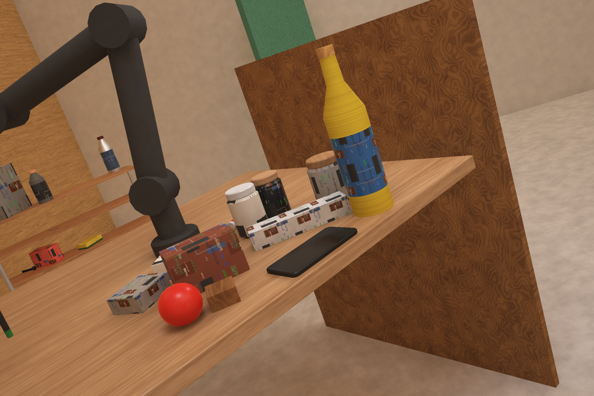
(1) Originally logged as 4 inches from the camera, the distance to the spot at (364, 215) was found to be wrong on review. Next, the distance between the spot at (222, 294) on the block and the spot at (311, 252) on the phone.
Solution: Approximately 6.4 inches
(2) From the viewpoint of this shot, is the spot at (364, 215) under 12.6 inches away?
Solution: No
